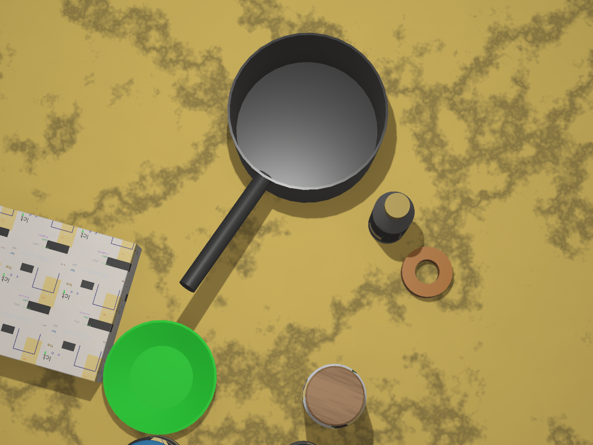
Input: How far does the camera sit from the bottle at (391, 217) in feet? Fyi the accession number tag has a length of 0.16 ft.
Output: ~4.7 ft
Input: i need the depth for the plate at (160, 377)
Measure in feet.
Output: ~5.1 ft
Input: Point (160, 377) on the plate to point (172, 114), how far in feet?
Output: ~1.1 ft
